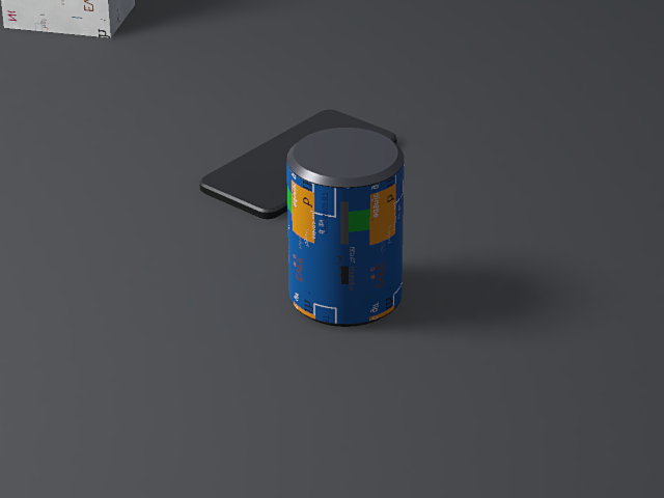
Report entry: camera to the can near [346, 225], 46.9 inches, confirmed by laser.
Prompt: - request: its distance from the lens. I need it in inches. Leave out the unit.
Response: 46.9

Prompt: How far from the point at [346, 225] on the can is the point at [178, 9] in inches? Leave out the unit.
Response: 20.3

